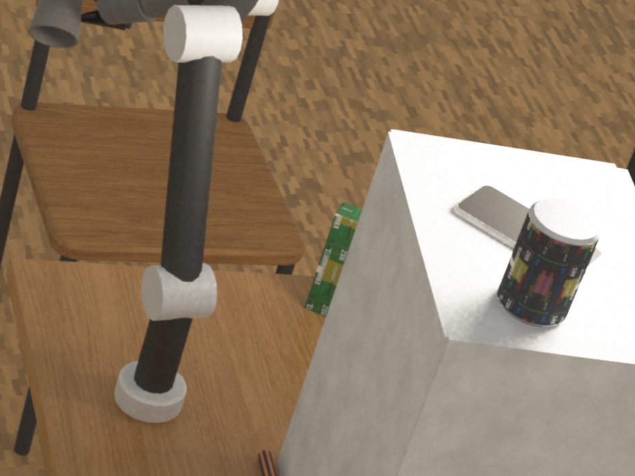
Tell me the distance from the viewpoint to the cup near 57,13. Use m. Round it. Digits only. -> 2.8
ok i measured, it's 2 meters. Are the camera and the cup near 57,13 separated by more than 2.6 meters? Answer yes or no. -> No
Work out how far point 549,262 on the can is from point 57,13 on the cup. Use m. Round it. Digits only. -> 0.7
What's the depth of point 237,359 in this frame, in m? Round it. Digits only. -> 2
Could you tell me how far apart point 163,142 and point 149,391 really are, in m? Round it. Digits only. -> 0.9
